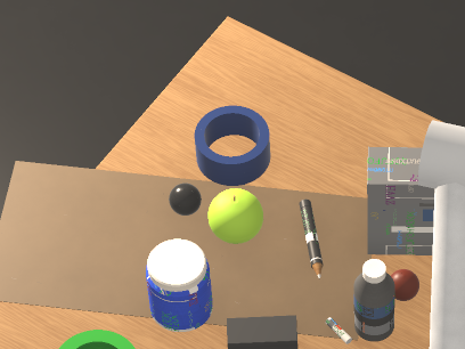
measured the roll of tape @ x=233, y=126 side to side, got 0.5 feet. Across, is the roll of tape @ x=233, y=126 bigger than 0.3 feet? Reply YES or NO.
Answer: YES
